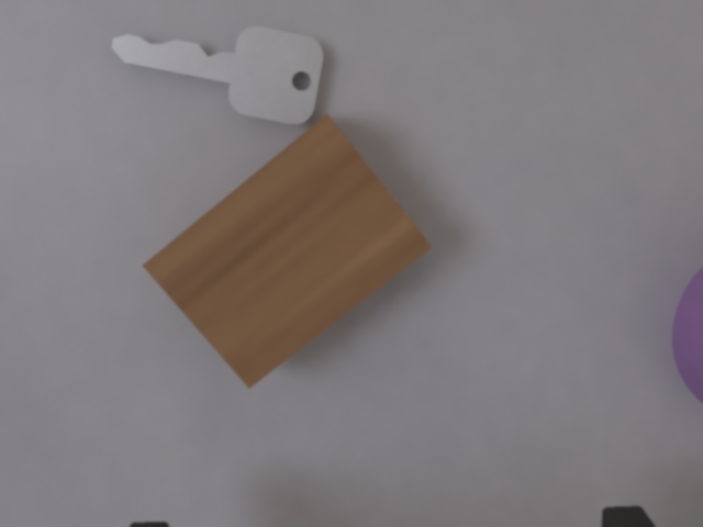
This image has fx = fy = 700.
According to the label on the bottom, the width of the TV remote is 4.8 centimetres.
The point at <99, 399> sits 16.6 centimetres from the camera.
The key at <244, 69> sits 14.9 centimetres from the camera.
